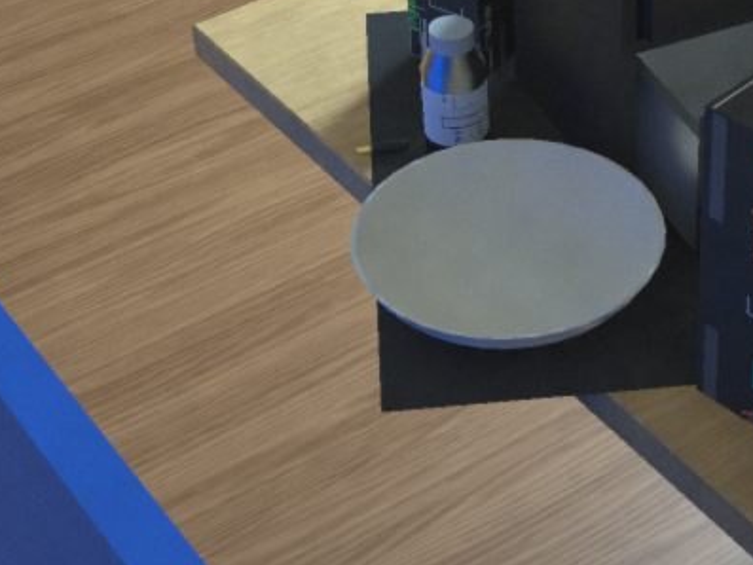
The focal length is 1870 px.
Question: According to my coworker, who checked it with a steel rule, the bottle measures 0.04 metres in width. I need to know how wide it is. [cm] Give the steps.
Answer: True span = 4.0 cm (your figure)
No estimate is needed, so the answer is 4.0 cm.
